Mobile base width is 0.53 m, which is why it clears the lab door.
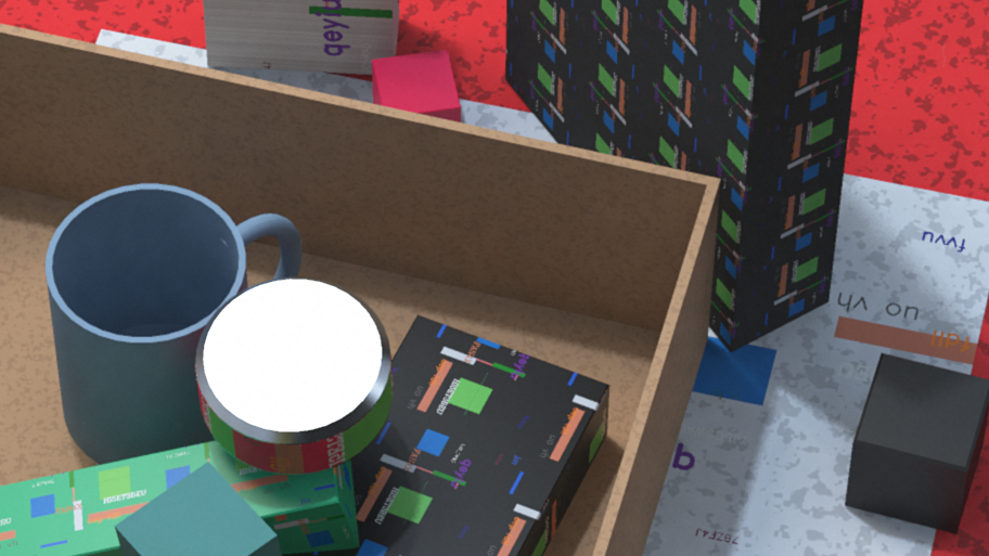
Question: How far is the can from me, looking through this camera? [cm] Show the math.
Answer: Actual size ≈ 8.4 cm
Opposite edges: (196, 376), (392, 376)
Size in the image = 392 − 196 = 196 px
Focal length ≈ 4330 px
Distance from the camera = focal length × actual size / size in the image = 4330 × 8.4 / 196 = 185.6 cm
